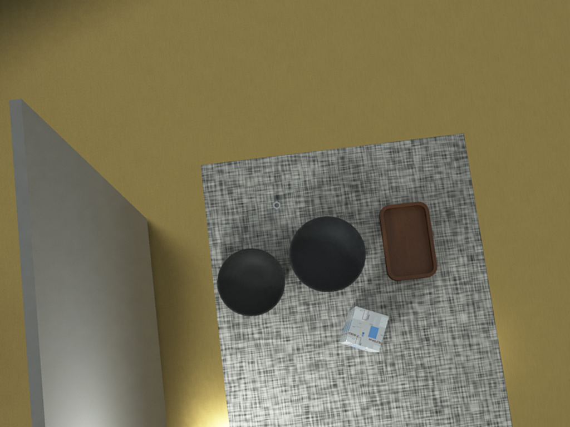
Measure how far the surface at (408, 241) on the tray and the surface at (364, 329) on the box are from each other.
0.31 metres.
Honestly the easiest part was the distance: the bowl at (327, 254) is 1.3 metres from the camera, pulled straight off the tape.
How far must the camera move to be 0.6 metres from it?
0.7 metres.
